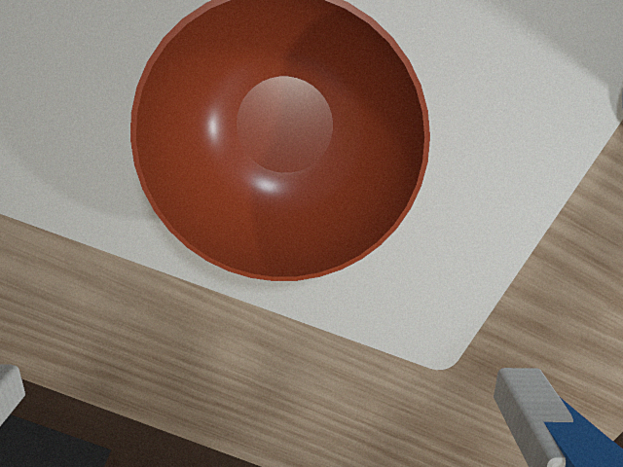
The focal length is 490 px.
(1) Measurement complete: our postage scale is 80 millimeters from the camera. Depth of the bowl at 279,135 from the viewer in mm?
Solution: I'd estimate 320 millimeters.
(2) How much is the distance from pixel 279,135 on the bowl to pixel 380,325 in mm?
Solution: 168 millimeters
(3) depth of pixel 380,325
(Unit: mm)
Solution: Estimated at 385 millimeters.
